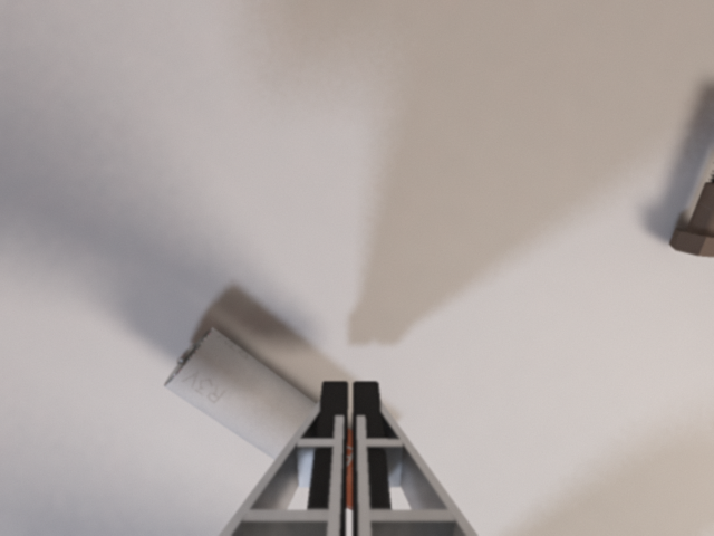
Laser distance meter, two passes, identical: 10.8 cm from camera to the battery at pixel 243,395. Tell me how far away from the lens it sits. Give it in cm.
10.8 cm.

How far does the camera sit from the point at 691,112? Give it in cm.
10.3 cm.

